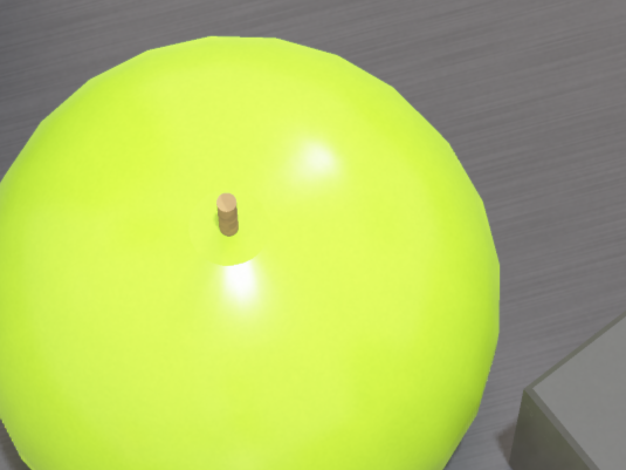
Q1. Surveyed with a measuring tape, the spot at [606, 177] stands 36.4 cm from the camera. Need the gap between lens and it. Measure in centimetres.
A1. 36.4 cm

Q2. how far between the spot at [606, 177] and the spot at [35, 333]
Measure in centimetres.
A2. 7.6 cm

